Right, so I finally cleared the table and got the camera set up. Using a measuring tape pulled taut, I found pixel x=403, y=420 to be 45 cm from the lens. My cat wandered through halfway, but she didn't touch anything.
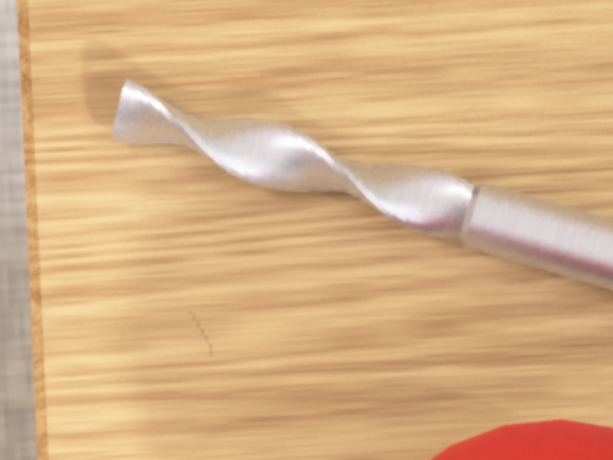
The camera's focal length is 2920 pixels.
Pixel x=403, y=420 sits 45 cm from the camera.
